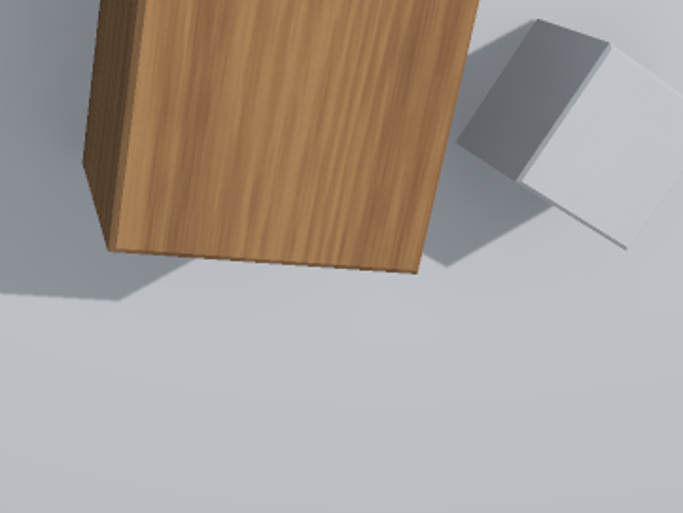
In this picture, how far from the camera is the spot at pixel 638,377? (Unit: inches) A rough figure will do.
11 inches
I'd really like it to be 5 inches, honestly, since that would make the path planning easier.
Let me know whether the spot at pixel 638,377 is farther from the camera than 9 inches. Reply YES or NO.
YES
